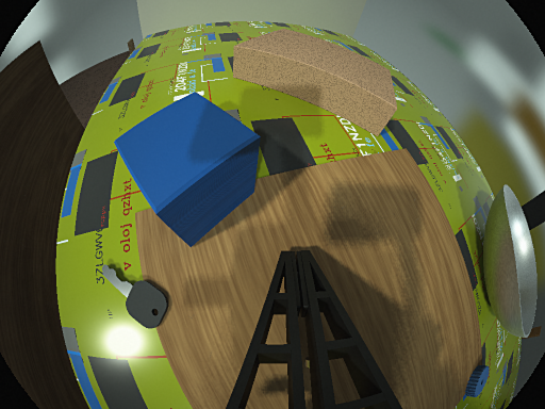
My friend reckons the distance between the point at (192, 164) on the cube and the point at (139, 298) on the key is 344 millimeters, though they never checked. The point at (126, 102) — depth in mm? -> Measured from the camera, the point at (126, 102) is 149 millimeters away.
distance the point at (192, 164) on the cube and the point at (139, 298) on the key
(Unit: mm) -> Between the point at (192, 164) on the cube and the point at (139, 298) on the key, the distance is 80 millimeters.
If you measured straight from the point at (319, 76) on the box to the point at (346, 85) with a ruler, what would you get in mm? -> Between the point at (319, 76) on the box and the point at (346, 85), the distance is 26 millimeters.
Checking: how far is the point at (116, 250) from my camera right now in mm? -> The point at (116, 250) is at a depth of 91 millimeters.
